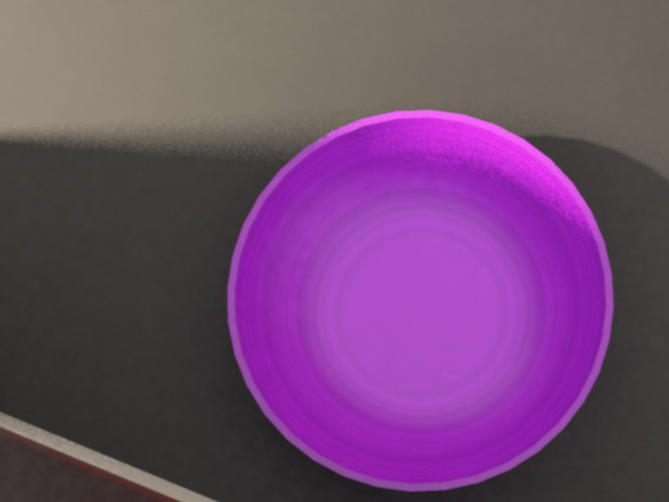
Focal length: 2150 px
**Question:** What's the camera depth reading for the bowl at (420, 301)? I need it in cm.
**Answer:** approximately 93.8 cm

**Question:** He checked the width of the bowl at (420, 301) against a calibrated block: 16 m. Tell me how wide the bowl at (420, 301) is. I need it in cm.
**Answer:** That 16 m doesn't fit this picture. I'd estimate 16.1 cm.

